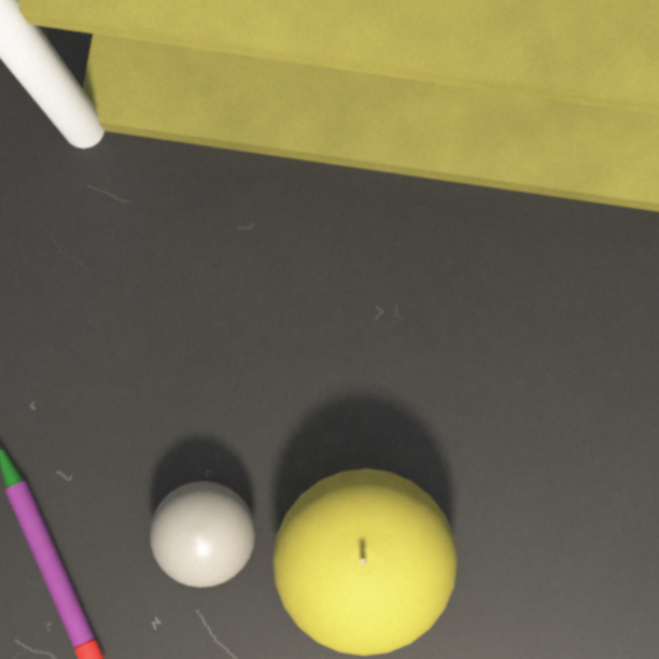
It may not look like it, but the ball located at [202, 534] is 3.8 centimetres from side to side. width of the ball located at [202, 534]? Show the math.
Actual size = 3.8 cm, as given
Answer: 3.8 cm
